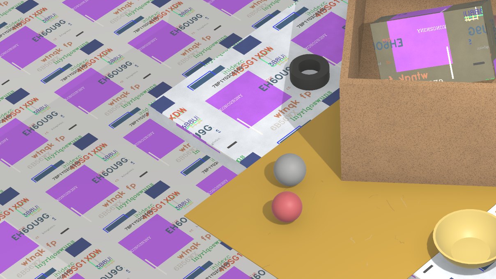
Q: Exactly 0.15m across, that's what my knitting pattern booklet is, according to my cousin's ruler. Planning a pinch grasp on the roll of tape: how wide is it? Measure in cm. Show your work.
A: Depth ~ 272.9 cm
Endpoints: (289, 72), (329, 72)
Size in the image = 329 - 289 = 40 px
Focal length ~ 1980 px
Physical size = depth * size in the image / focal length = 272.9 * 40 / 1980 = 5.5 cm
